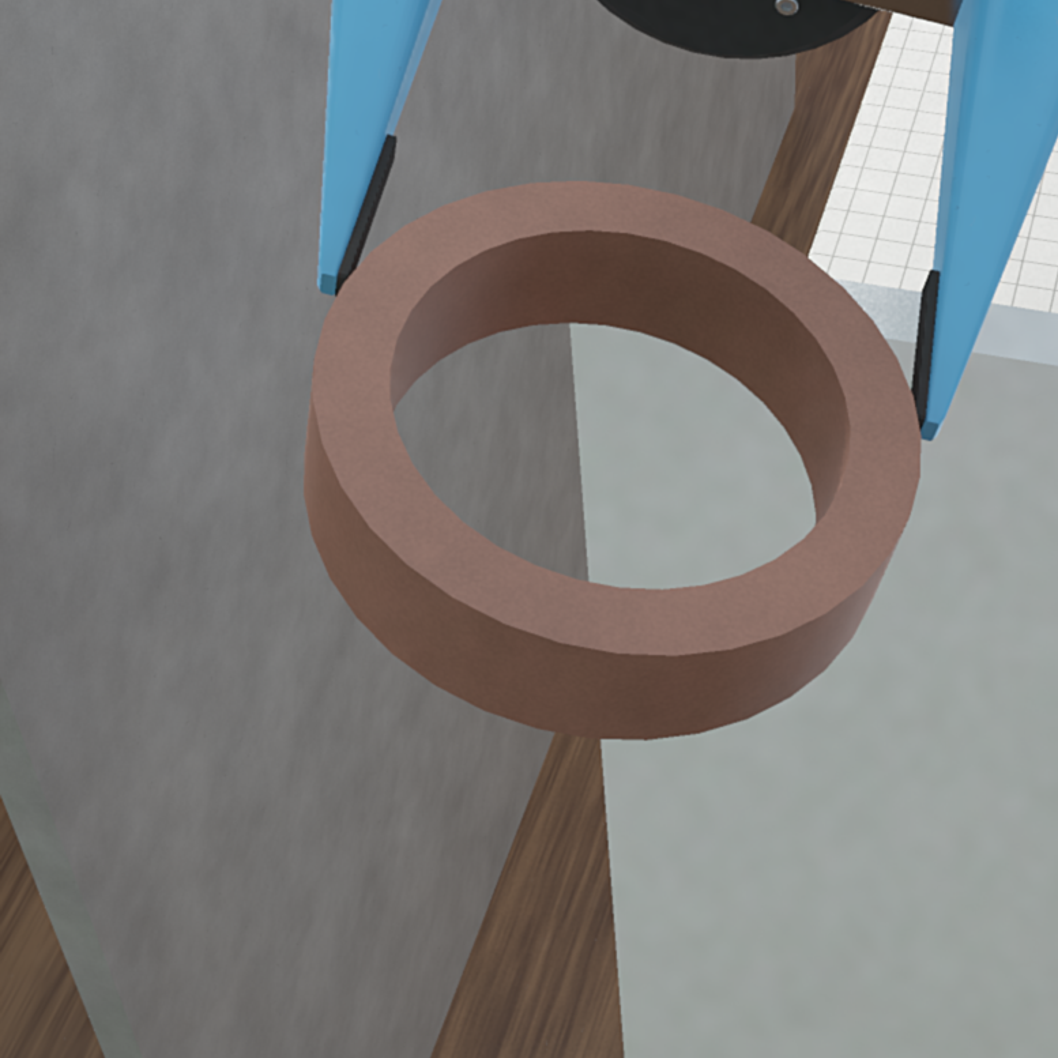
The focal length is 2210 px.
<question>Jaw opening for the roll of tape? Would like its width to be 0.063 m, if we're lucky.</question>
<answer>0.096 m.</answer>
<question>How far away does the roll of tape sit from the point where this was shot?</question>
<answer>0.329 m.</answer>
